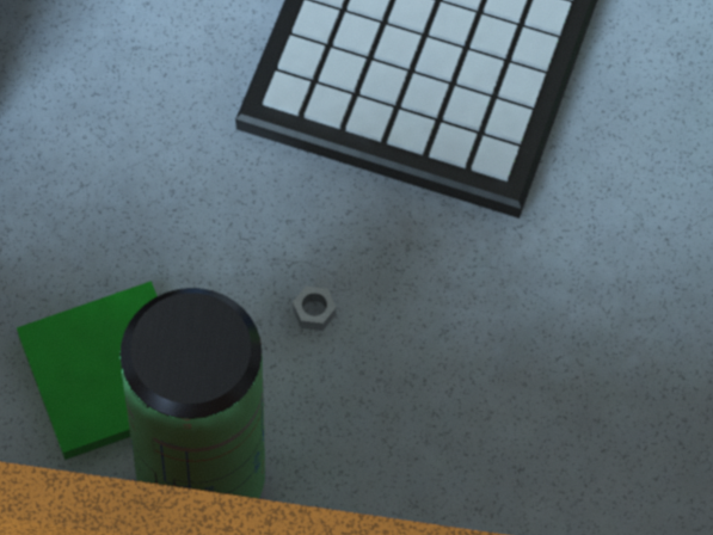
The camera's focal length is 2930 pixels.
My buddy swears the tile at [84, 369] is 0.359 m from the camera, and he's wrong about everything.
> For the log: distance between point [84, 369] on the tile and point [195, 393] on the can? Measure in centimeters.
14.9cm.
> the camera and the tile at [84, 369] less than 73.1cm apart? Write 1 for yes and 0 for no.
0
